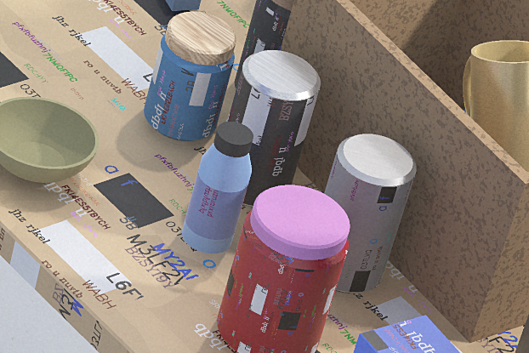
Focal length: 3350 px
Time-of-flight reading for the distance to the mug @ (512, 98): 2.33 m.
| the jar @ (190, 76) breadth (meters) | 0.05 |
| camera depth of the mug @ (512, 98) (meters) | 2.33 |
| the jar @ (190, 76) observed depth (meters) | 2.39 |
